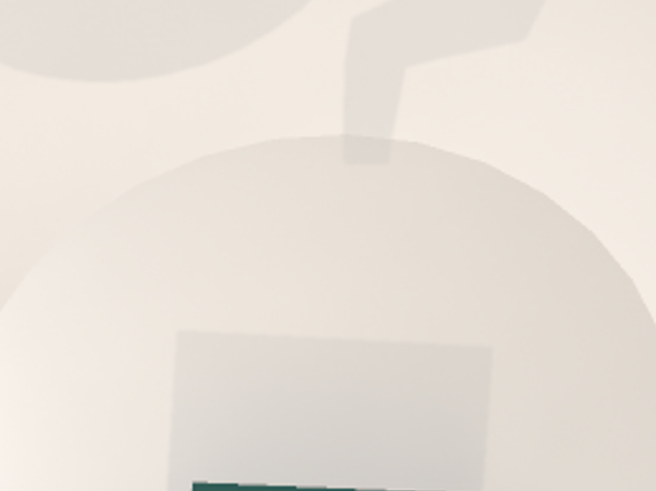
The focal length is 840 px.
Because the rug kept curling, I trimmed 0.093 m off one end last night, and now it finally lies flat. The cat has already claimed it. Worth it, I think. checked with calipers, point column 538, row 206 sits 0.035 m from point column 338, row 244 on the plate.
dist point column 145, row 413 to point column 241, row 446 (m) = 0.019
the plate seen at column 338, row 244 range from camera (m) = 0.148
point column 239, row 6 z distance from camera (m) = 0.127
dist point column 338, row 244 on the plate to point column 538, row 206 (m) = 0.035
